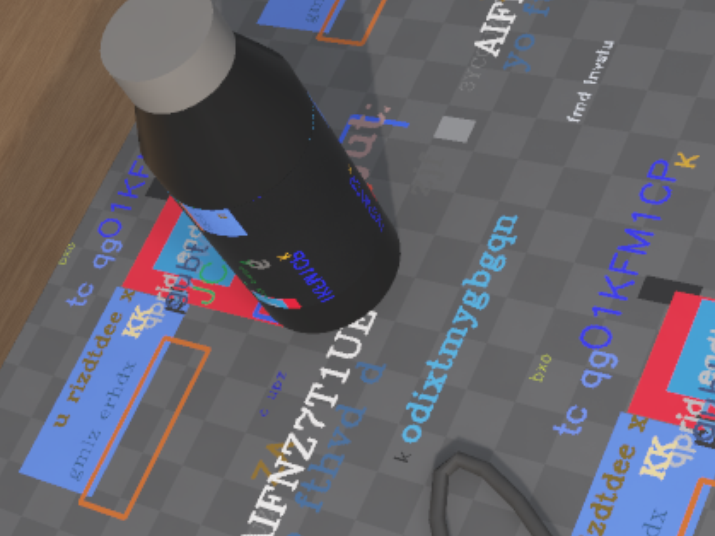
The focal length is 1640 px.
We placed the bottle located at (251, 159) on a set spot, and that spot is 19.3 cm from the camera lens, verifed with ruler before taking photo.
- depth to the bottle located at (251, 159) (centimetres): 19.3
